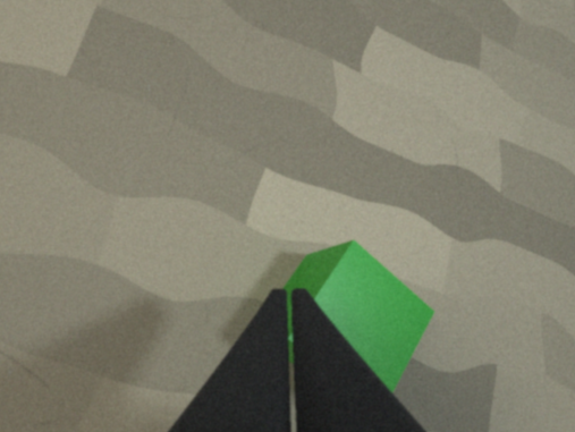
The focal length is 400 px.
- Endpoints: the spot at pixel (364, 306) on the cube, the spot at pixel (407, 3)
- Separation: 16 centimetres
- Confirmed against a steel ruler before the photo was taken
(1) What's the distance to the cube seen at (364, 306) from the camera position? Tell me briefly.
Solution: The camera is 11.5 centimetres from the cube seen at (364, 306).
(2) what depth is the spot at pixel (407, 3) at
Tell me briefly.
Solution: 20 centimetres from the camera.
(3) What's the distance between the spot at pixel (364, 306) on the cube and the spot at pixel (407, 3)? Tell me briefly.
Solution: I get 16 centimetres.
